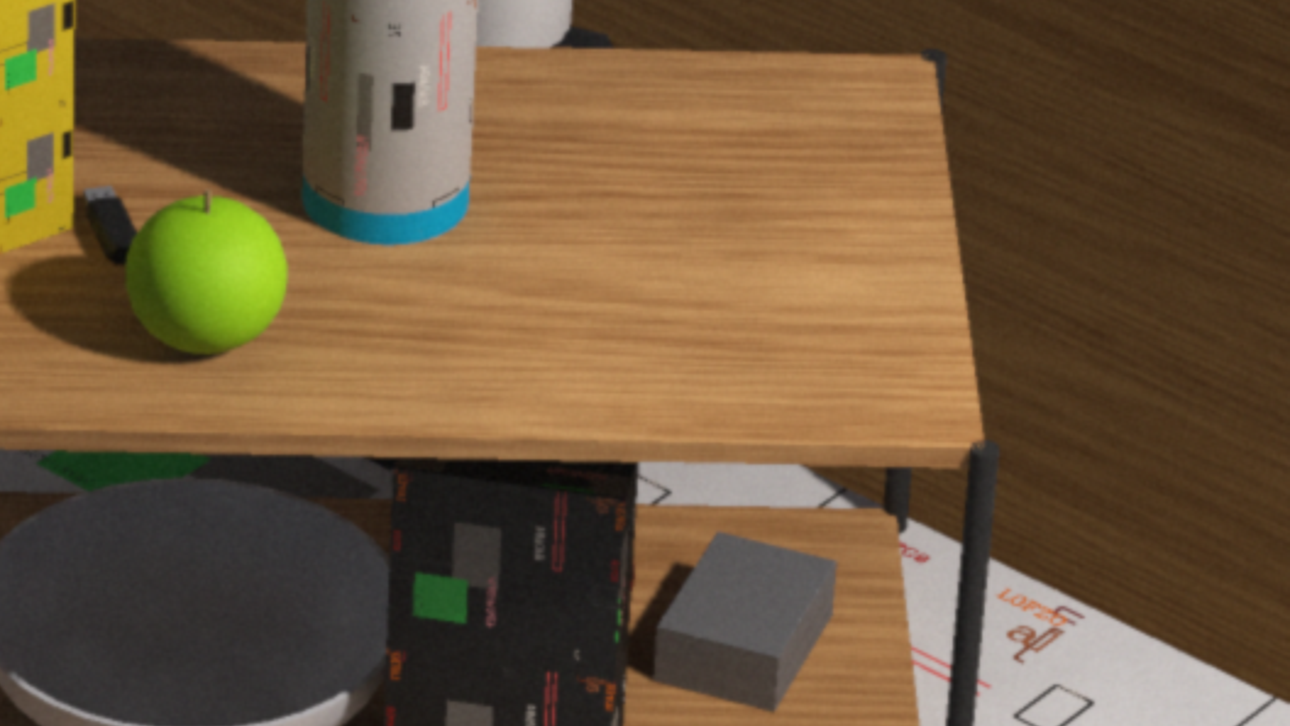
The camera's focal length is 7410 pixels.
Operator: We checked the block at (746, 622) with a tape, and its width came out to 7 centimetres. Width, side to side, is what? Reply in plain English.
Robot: The block at (746, 622) has a width of 7 centimetres.
